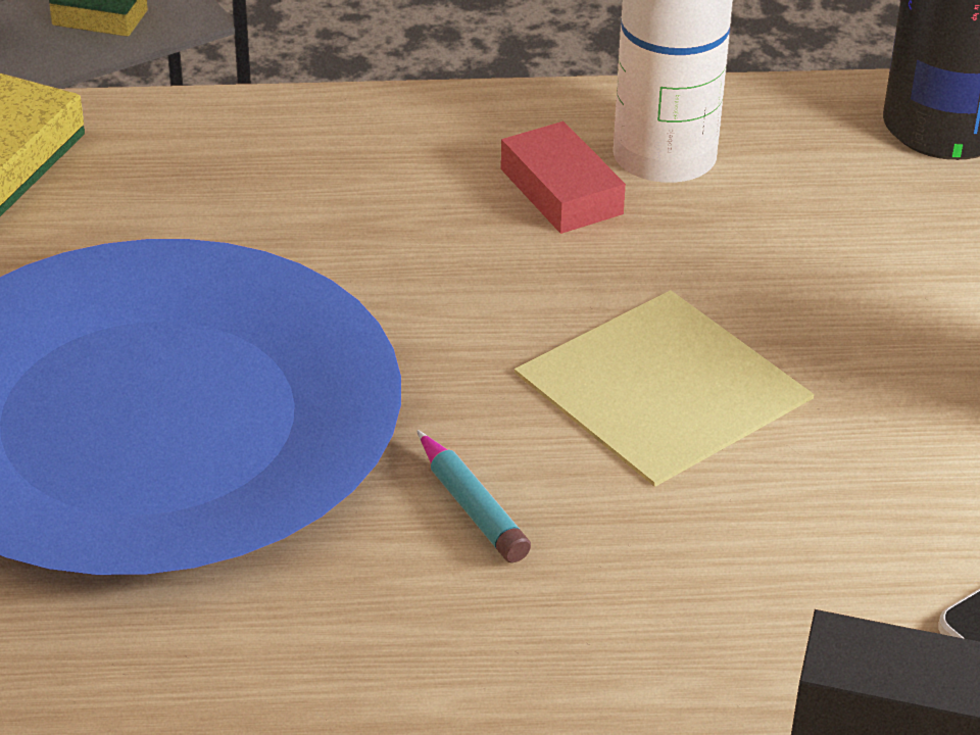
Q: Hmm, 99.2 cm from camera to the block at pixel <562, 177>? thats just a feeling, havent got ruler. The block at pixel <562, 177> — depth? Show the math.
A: Actual size ≈ 4.6 cm
Endpoints: (533, 204), (590, 149)
Size in pixels = √((590 - 533)² + (204 - 149)²) = 79 px
Focal length ≈ 2230 px
Distance = focal length · actual size / size in pixels = 2230 · 4.6 / 79 = 129.8 cm
